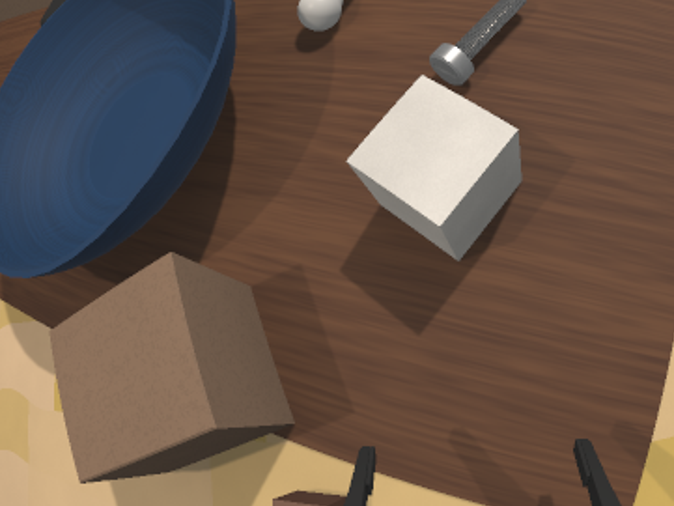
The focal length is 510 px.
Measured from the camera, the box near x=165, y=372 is 161 mm away.
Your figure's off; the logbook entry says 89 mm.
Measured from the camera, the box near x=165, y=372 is 89 mm away.
